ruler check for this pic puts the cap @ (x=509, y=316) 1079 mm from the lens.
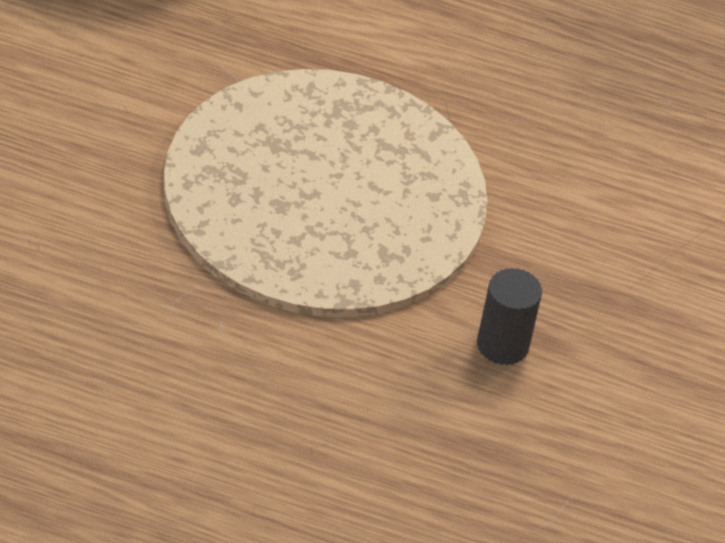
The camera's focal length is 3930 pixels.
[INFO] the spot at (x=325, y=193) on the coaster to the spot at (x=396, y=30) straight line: 75 mm.
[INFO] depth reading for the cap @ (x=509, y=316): 1079 mm.
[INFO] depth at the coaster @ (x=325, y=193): 1124 mm.
